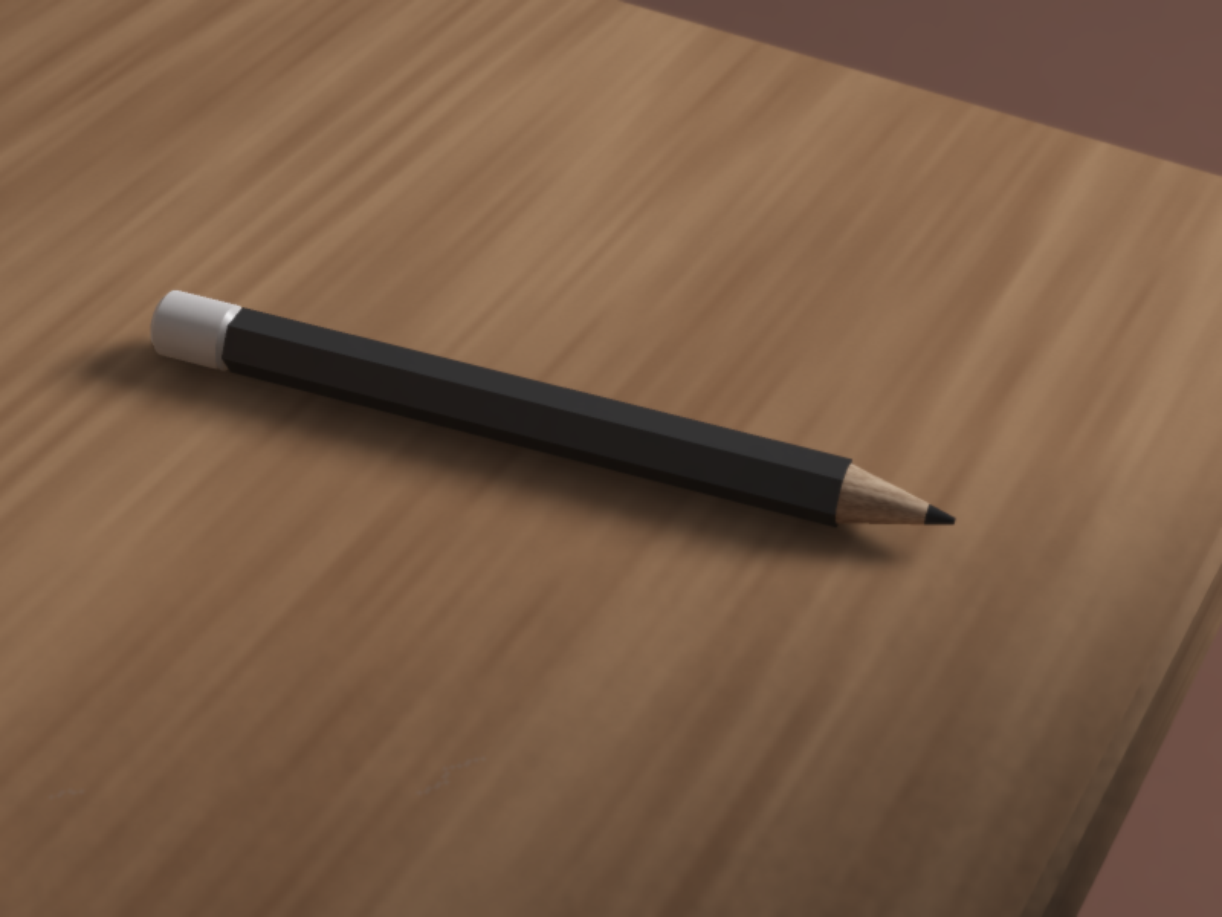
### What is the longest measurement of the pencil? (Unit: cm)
12.2

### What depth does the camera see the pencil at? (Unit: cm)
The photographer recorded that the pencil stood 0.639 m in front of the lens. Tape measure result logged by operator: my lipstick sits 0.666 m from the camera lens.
63.9

